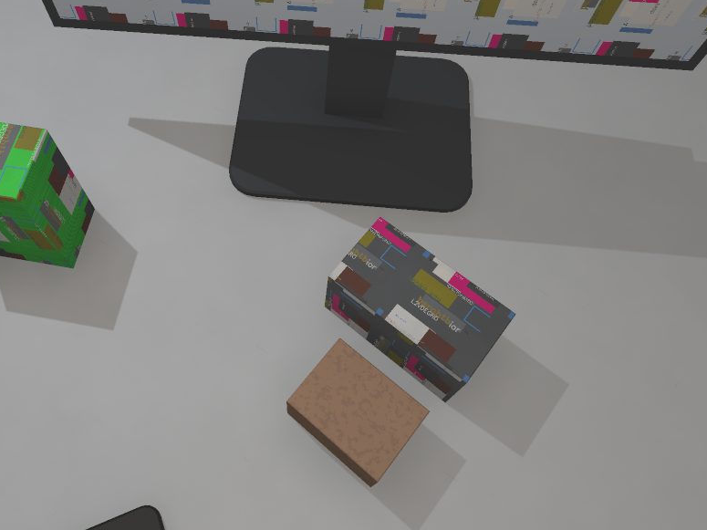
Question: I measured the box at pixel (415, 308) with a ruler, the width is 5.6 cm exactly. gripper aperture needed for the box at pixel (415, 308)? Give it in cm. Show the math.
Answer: Physical size = 5.6 cm, as given
Answer: 5.6 cm
